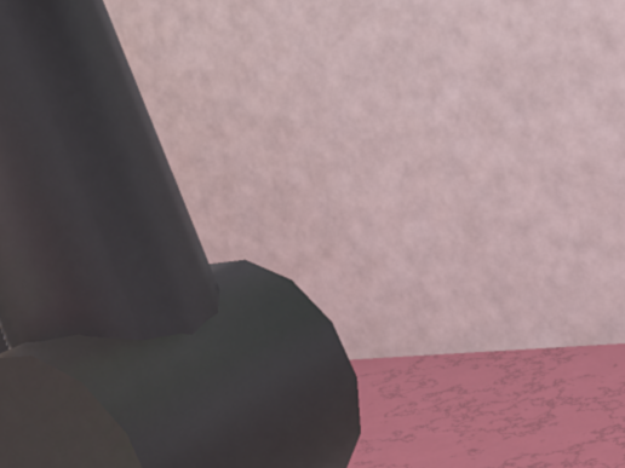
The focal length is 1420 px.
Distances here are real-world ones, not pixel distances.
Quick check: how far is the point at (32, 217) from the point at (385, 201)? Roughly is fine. 346 centimeters.
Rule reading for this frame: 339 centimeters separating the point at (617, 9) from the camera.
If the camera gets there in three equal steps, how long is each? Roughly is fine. 113 centimeters.
